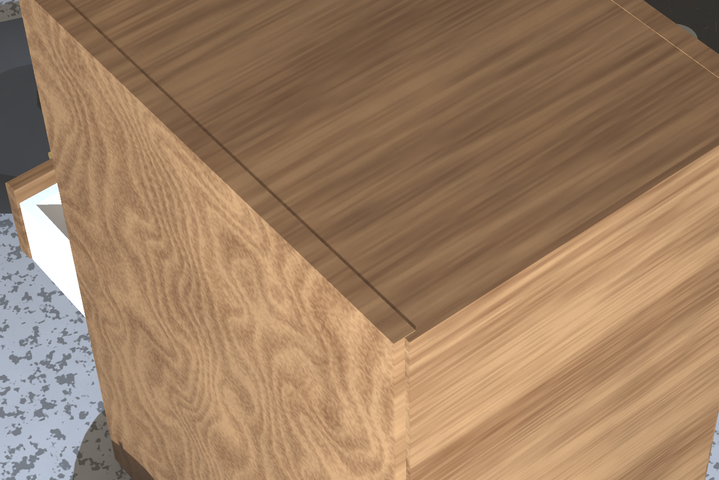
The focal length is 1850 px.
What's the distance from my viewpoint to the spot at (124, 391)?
The camera is 47.1 in from the spot at (124, 391).

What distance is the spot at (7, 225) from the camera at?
Depth: 57.3 in.

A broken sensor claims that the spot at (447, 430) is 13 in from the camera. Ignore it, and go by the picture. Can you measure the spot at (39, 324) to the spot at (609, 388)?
That's roughly 22 in.

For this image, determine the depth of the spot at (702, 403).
It's about 41.9 in away.

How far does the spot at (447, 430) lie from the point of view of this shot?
Roughly 34.7 in from the viewpoint.

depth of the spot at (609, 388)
About 38.2 in.

